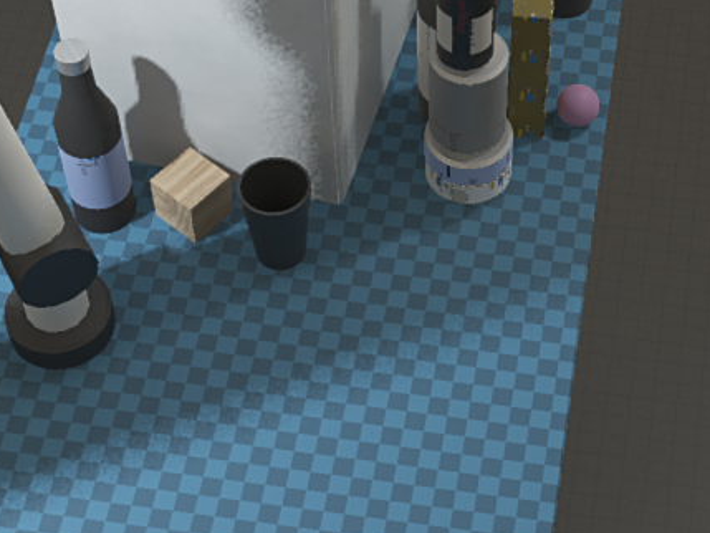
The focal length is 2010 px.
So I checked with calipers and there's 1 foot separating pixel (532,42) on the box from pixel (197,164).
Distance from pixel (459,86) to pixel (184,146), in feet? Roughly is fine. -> About 1 foot.
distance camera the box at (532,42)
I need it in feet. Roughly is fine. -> About 6 feet.
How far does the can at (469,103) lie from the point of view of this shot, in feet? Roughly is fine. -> About 5 feet.
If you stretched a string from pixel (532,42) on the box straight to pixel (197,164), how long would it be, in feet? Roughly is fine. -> 1 foot.
